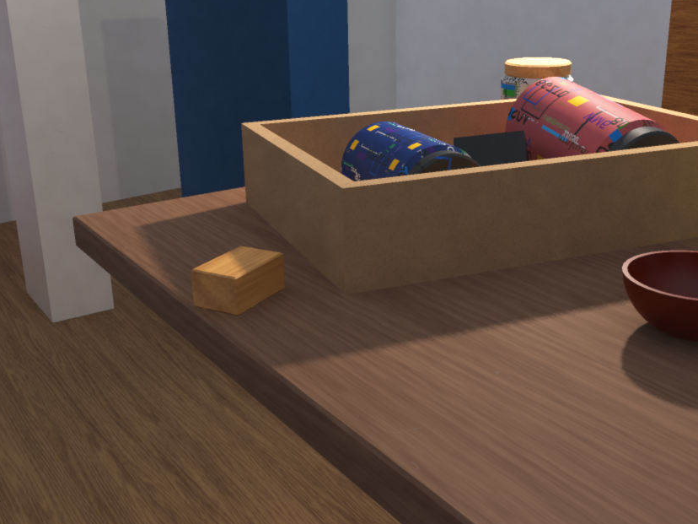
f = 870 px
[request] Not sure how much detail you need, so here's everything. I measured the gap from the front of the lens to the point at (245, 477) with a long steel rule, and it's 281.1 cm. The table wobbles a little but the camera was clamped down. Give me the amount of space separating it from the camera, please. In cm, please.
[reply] 281.1
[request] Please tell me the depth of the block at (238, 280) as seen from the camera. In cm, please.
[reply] 76.8
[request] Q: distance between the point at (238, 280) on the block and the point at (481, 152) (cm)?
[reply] 38.8
